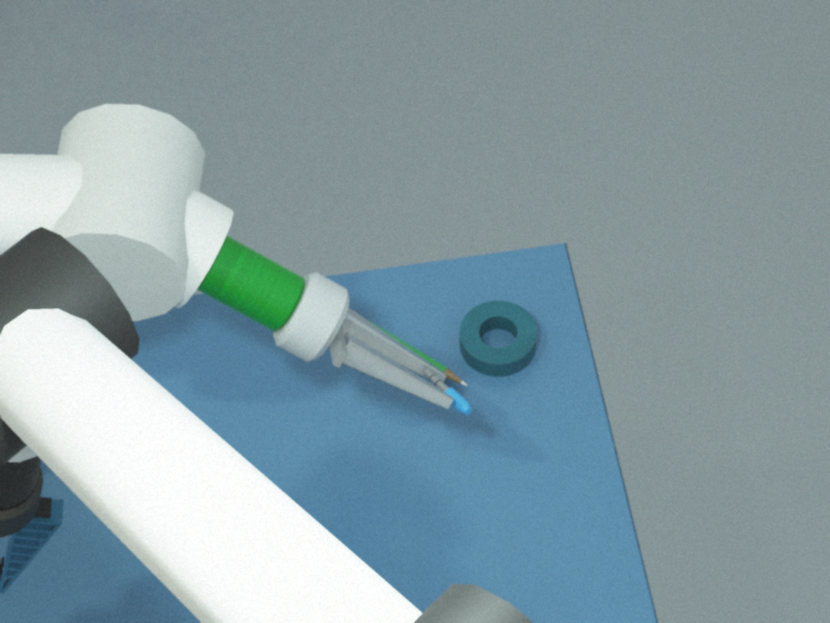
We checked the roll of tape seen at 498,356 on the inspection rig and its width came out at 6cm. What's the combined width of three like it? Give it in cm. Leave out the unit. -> 18
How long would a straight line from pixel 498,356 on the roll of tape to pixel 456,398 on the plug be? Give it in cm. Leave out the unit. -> 15
